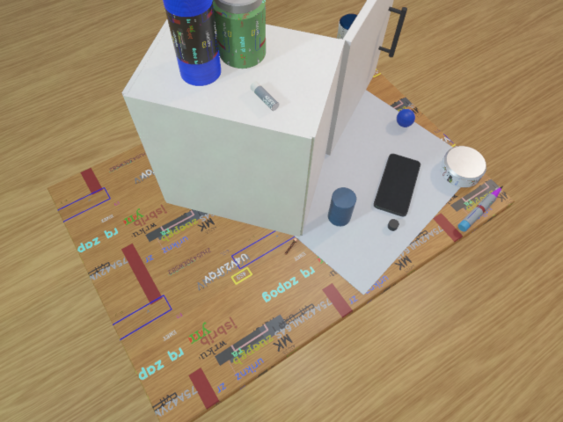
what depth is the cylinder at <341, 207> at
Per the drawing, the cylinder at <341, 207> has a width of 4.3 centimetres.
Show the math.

Actual size ≈ 4.3 cm (as stated)
Opposite edges: (330, 203), (353, 210)
Apparent size = √((353 − 330)² + (210 − 203)²) = 24 px
Focal length ≈ 450 px
Distance = focal length × actual size ÷ apparent size = 450 × 4.3 ÷ 24 = 80.6 cm
